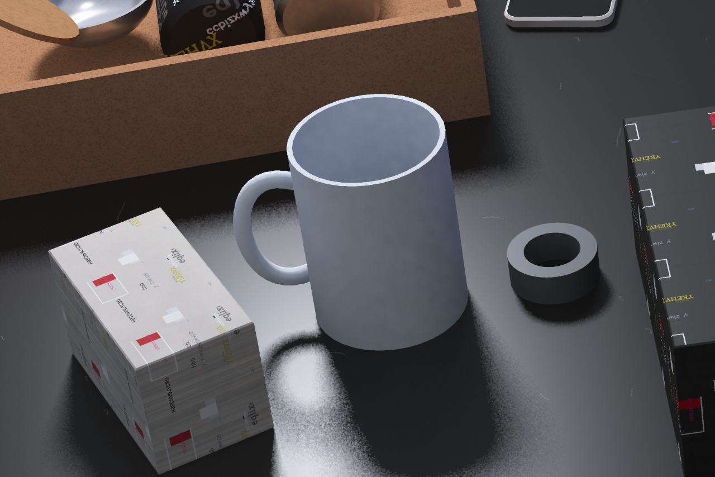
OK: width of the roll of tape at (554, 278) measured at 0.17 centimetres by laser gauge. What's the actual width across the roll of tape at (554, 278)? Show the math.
0.17 centimetres can't be right, so I'll go by the picture.
Depth ~ 170.2 cm
Opposite edges: (509, 269), (598, 257)
Span in pixels = sqrt((598 - 509)**2 + (269 - 257)**2) = 90 px
Focal length ~ 3060 px
Physical span = depth * span in pixels / focal length = 170.2 * 90 / 3060 = 5.0 cm
